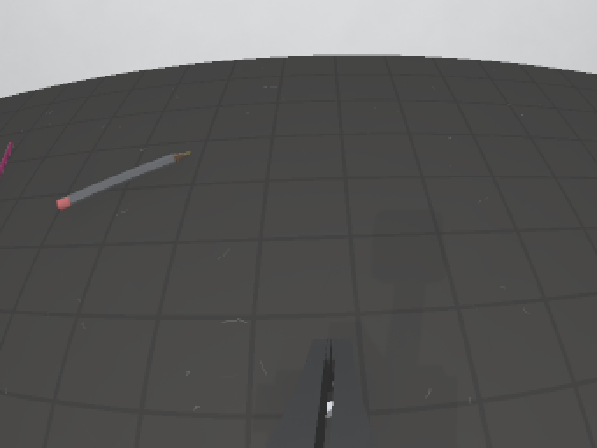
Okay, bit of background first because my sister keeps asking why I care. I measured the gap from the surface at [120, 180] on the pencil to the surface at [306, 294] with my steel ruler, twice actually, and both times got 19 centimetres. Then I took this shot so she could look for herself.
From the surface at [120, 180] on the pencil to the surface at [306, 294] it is 19 centimetres.
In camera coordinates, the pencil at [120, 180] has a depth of 33 centimetres.
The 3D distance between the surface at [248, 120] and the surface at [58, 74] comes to 41.3 centimetres.
